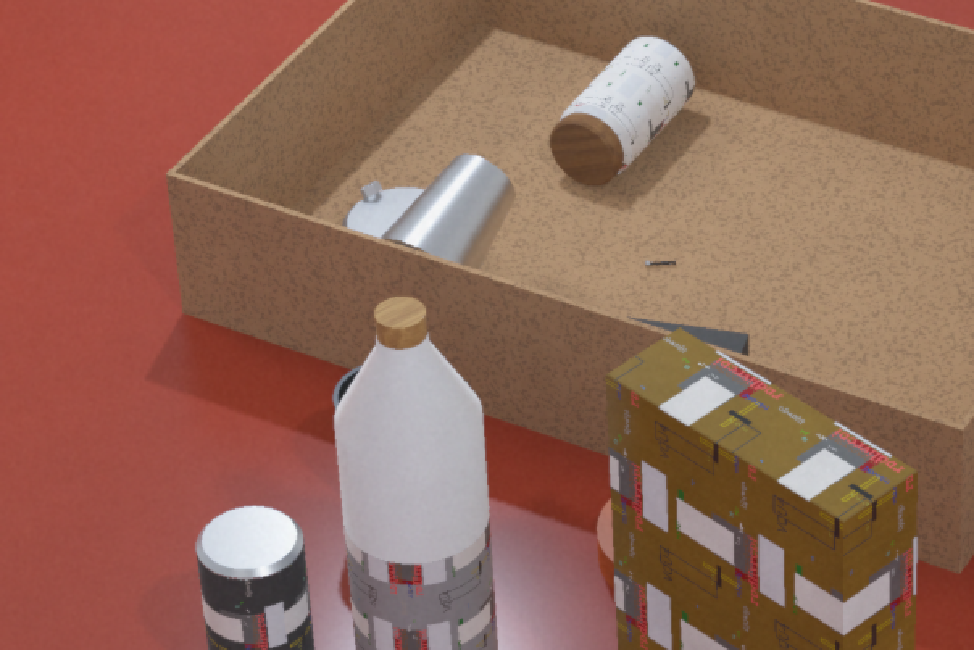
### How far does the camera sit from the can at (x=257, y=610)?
Its depth is about 8.9 ft.

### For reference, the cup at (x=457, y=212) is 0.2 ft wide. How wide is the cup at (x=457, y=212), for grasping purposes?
The stated value is 0.2 ft.

